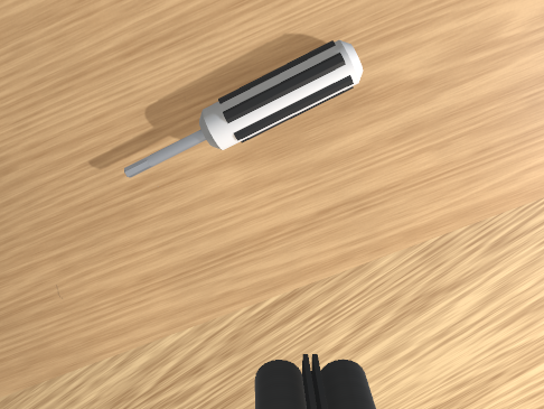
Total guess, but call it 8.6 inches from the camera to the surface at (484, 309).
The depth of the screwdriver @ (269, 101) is 7 inches.
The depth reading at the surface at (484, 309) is 9 inches.
